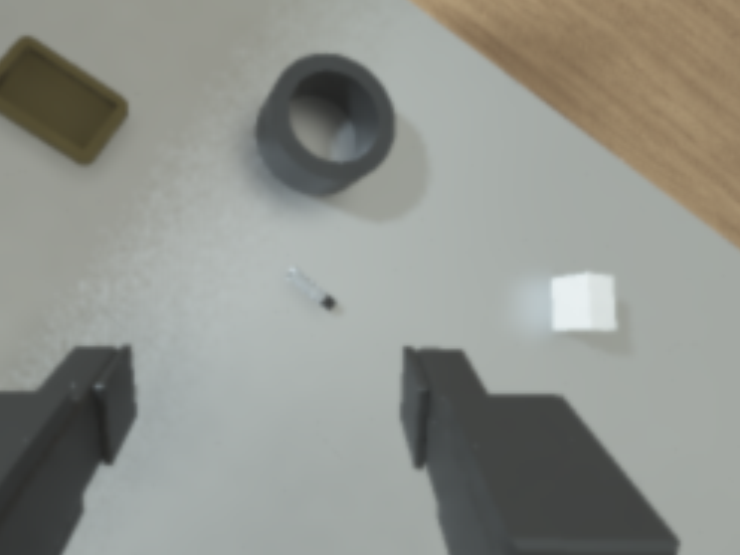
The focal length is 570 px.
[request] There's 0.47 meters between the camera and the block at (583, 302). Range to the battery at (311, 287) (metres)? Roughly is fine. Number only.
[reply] 0.4
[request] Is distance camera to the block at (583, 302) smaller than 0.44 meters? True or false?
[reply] False.
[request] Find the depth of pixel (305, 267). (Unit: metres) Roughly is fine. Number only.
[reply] 0.41
